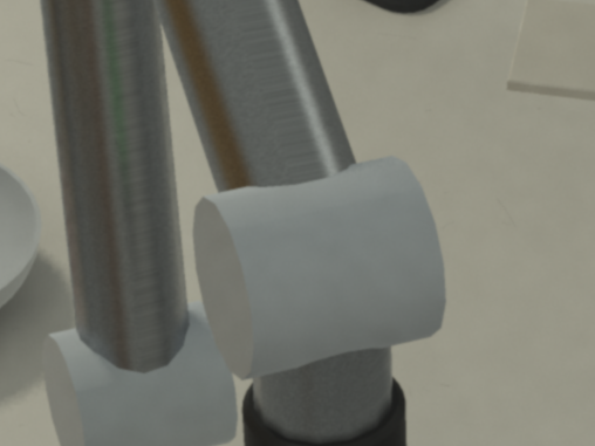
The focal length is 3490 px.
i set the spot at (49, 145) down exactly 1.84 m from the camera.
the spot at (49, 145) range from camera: 1.84 m
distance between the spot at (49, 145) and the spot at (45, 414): 0.21 m
